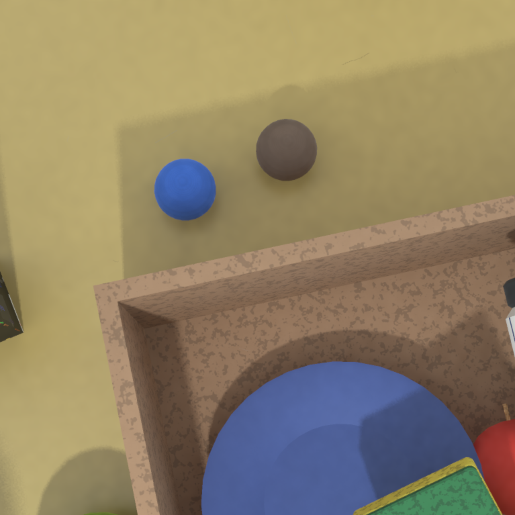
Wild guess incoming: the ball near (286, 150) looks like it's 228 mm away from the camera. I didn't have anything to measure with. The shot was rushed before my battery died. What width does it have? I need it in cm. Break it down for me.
Depth ~ 60.7 cm
Opposite edges: (256, 150), (316, 150)
Span in pixels = 316 - 256 = 60 px
Focal length ~ 950 px
Physical span = depth * span in pixels / focal length = 60.7 * 60 / 950 = 3.8 cm
